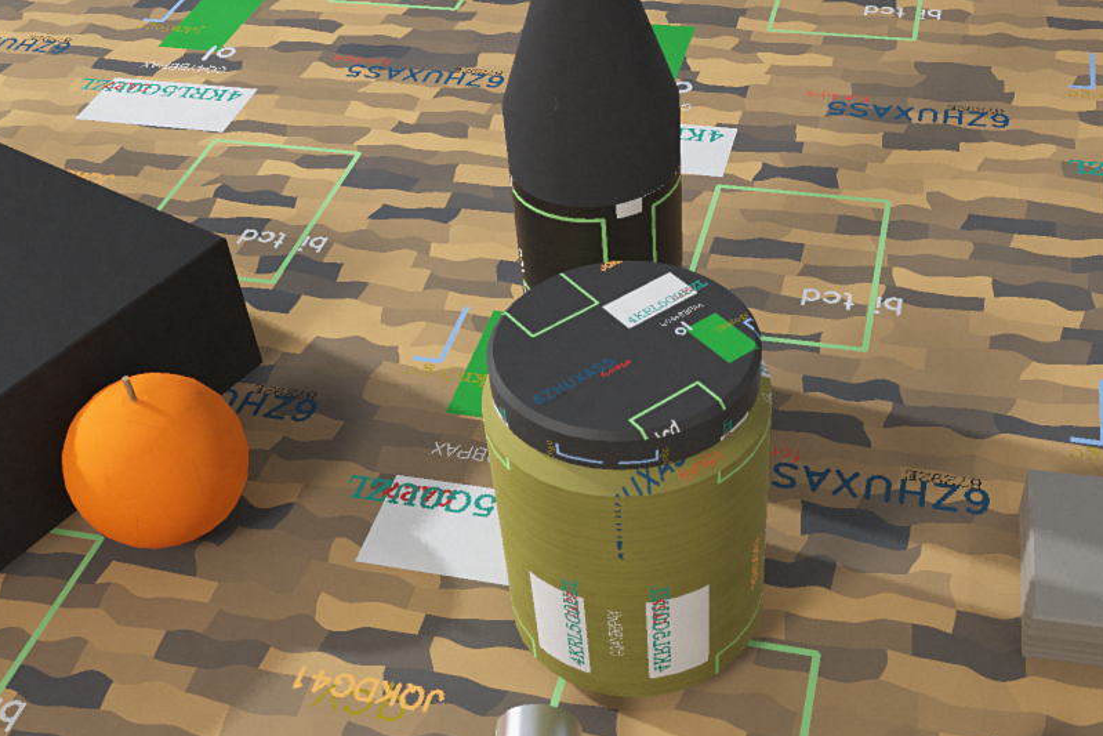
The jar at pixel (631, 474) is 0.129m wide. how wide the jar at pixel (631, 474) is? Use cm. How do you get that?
Physical size = 12.9 cm (from the question)
No estimate is needed, so the answer is 12.9 cm.
